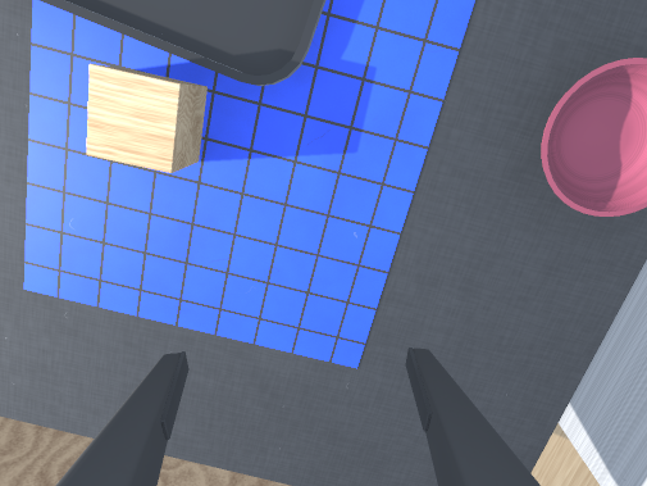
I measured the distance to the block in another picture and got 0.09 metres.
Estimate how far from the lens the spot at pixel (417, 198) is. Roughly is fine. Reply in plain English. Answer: The spot at pixel (417, 198) sits about 0.28 metres away.
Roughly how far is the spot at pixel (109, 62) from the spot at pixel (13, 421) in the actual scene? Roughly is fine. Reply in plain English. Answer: Around 0.36 metres.
